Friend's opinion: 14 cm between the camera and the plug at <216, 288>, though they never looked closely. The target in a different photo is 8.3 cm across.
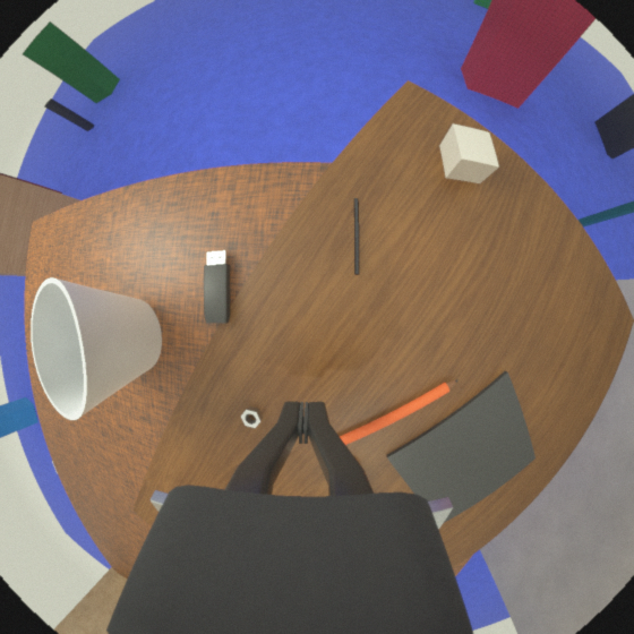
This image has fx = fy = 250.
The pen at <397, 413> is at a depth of 15 cm.
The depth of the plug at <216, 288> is 16 cm.
